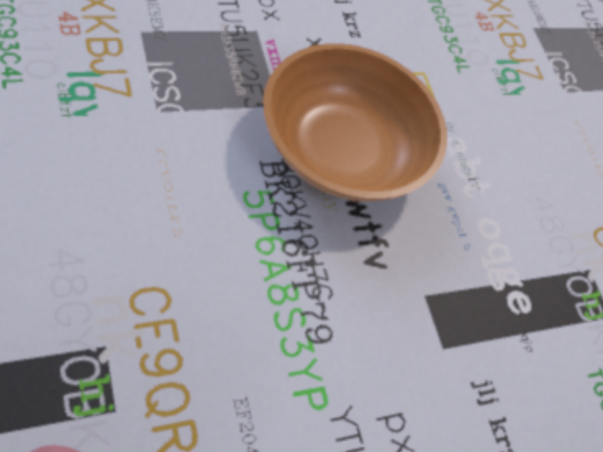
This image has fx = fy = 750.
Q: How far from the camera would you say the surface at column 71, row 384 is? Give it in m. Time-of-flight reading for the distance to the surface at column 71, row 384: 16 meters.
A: About 0.251 meters, going by the photo. Is 16 meters a typo?
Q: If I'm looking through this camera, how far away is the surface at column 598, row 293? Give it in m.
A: 0.319 meters
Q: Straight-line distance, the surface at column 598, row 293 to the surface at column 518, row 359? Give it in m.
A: 0.055 meters
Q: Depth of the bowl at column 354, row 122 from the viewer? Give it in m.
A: 0.33 meters
